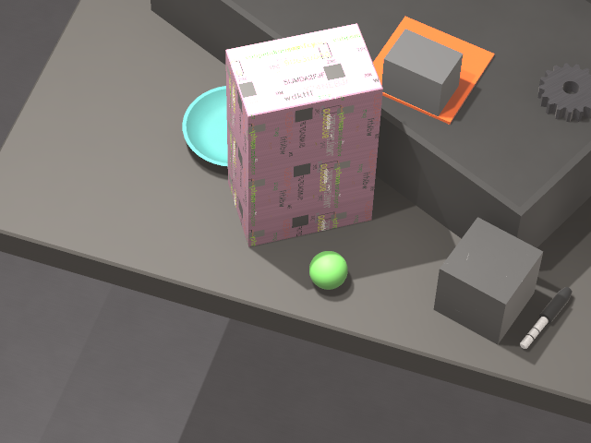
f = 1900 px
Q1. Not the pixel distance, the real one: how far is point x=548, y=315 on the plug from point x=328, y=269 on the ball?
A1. They're about 0.16 meters apart.

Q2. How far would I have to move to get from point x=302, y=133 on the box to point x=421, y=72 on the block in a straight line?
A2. About 0.18 meters apart.

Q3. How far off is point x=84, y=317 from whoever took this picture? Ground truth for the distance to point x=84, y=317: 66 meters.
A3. Roughly 2.47 meters. The 66 meters figure must have the wrong number or unit.

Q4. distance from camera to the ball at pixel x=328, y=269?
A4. That's 1.39 meters.

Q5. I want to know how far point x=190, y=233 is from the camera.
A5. It's roughly 1.44 meters from the lens.

